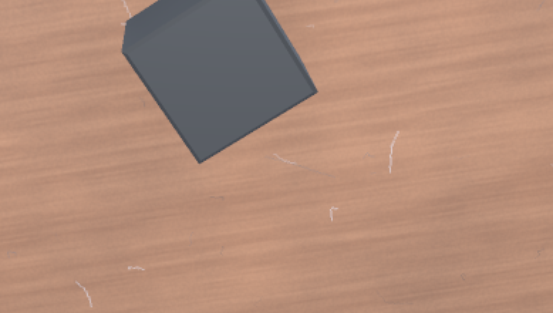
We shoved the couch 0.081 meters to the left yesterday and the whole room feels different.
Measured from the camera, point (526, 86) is 0.242 meters away.
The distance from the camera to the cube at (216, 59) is 0.198 meters.
